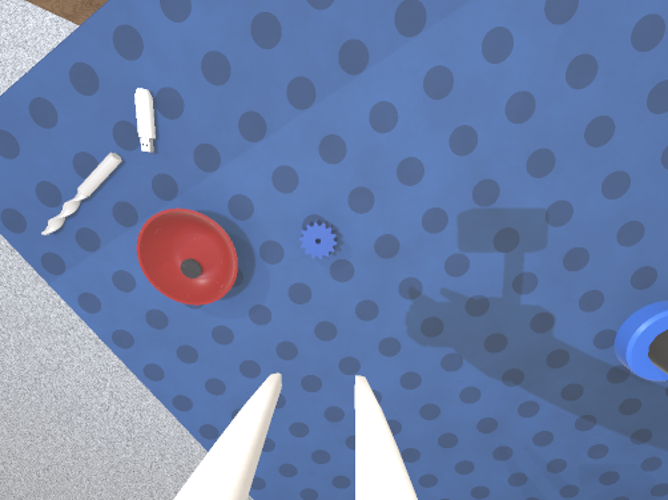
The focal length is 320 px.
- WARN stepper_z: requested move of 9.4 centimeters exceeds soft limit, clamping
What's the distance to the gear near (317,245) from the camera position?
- It's about 31 centimeters away.
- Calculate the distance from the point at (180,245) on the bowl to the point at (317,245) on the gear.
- My estimate is 14.4 centimeters.
